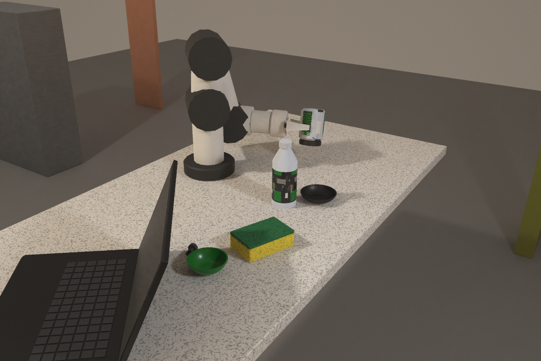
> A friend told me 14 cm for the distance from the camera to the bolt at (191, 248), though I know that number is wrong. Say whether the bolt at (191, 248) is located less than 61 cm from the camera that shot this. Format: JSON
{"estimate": false}
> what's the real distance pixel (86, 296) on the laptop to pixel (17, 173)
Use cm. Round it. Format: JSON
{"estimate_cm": 245}
